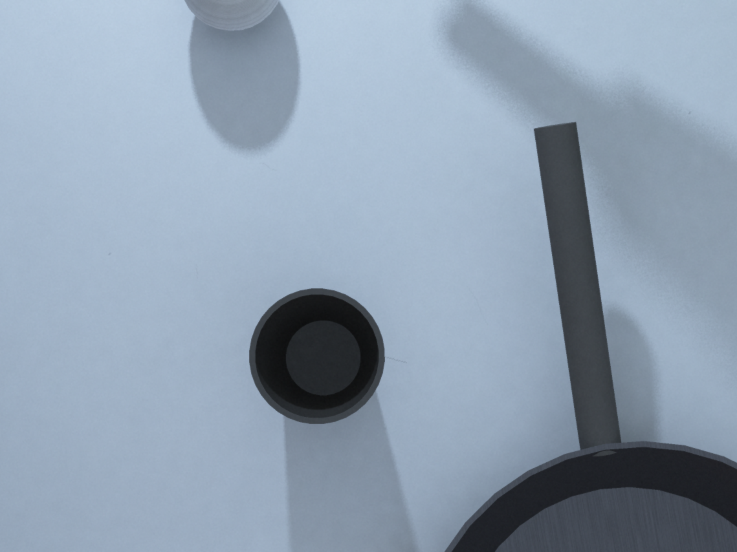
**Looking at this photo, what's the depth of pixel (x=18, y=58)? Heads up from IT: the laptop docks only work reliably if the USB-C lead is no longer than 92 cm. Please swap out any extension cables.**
78 cm

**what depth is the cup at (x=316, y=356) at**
76.3 cm

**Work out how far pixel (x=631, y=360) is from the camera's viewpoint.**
76.6 cm

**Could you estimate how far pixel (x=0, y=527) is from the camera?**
76.2 cm

